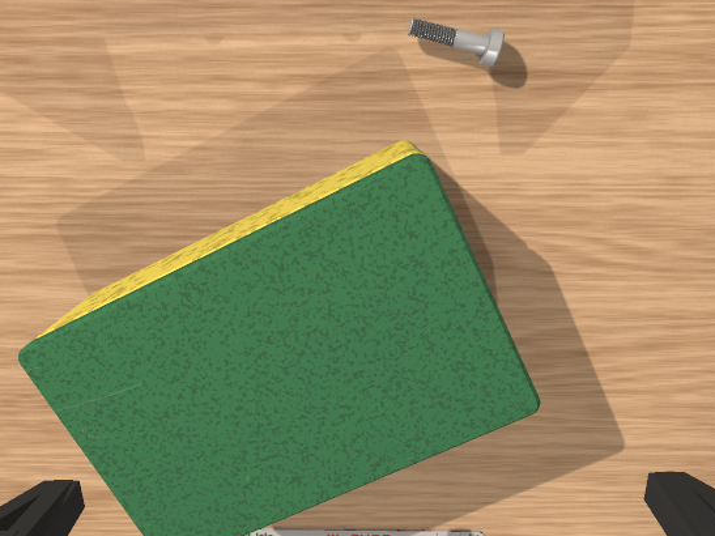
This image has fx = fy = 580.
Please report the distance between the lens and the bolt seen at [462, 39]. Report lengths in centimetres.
Around 14.9 cm
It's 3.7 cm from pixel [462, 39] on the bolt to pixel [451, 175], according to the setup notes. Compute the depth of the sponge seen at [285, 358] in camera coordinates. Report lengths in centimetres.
Around 13.8 cm
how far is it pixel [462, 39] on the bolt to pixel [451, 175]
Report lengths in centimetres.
3.7 cm
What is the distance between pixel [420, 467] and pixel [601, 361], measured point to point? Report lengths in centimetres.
Around 6.8 cm
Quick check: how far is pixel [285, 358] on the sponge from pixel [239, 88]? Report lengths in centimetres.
Around 7.6 cm
